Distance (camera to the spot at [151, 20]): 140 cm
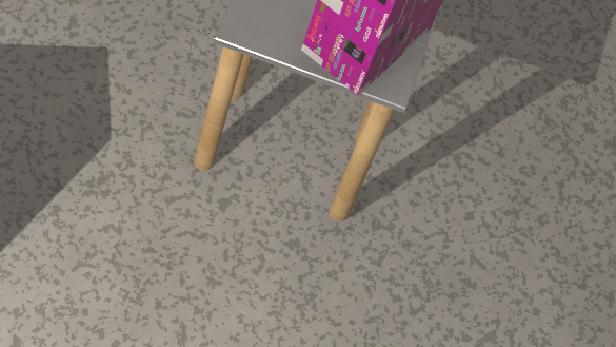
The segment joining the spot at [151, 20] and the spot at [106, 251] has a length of 23 cm.
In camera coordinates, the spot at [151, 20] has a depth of 140 cm.
